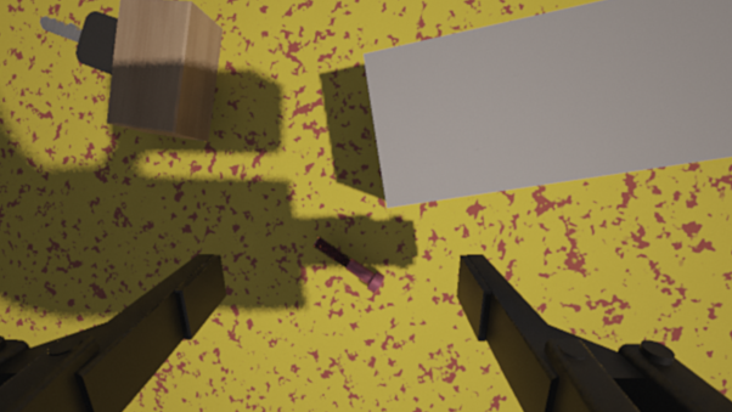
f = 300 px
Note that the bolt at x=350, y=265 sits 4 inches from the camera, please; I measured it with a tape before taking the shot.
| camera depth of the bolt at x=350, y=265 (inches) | 4 |
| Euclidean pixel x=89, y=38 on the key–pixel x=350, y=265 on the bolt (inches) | 5 |
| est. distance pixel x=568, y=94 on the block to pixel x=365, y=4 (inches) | 3 |
